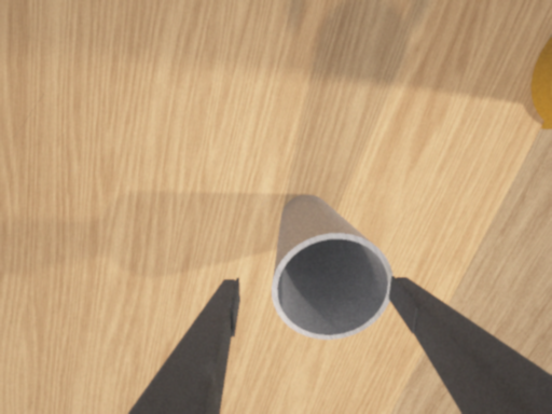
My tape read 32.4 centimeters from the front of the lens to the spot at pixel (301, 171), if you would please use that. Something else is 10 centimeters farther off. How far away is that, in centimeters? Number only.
42.4
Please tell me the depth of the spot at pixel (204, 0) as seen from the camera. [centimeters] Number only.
27.2
